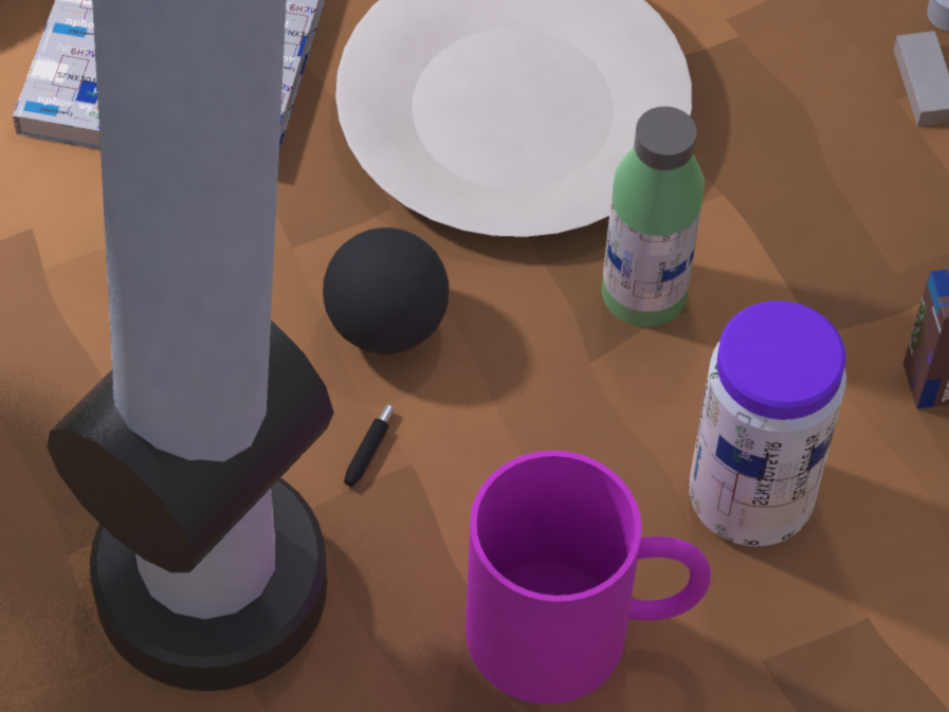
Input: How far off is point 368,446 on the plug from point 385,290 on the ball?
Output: Looks like 0.08m.
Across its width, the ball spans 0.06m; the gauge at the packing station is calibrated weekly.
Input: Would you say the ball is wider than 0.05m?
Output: Yes.
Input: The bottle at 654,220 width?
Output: 0.04m
